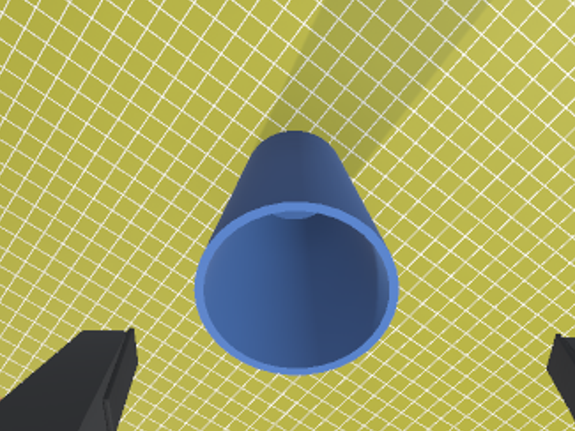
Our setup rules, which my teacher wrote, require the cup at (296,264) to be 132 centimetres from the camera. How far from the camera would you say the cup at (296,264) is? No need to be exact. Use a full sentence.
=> The distance between the lens and the cup at (296,264) is 26 centimetres.
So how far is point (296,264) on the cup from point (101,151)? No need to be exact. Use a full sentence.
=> Point (296,264) on the cup and point (101,151) are 11 centimetres apart.
